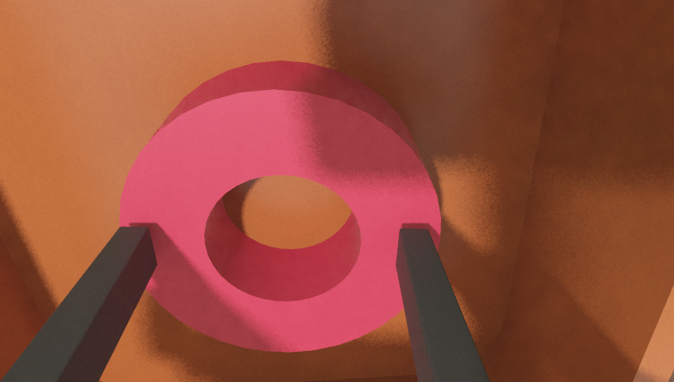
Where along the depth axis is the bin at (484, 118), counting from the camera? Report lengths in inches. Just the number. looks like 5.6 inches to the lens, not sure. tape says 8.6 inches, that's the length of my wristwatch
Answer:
4
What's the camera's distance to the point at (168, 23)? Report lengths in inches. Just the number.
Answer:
3.5
